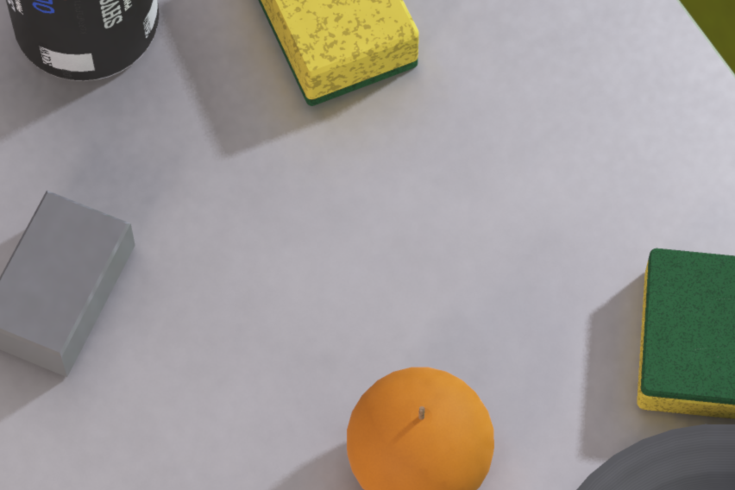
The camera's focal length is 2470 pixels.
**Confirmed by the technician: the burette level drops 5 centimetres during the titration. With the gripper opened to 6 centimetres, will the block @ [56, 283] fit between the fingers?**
yes

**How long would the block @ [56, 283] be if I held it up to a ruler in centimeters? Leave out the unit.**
8

